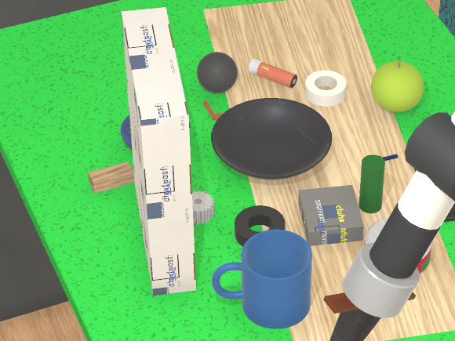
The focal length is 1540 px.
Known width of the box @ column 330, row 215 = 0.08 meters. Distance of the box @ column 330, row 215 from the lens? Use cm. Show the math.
Physical size ≈ 8.0 cm (from the question)
Opposite edges: (301, 218), (359, 212)
Size in pixels = √((359 - 301)² + (218 - 212)²) = 58 px
Depth = focal length · physical size / size in pixels = 1540 · 8.0 / 58 = 212.4 cm
